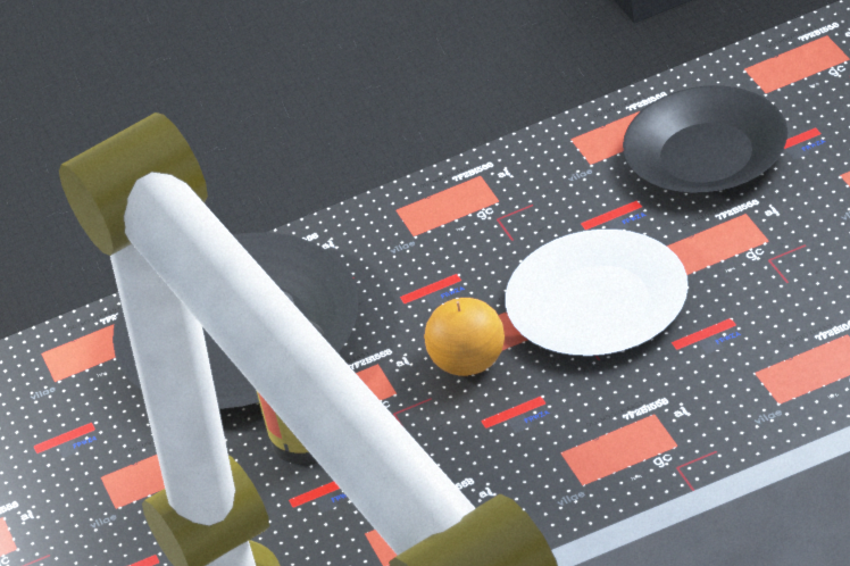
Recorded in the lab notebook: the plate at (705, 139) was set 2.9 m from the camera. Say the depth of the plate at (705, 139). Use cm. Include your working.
Distance from the camera = 290.0 cm (your figure)
So the depth is 290.0 cm.
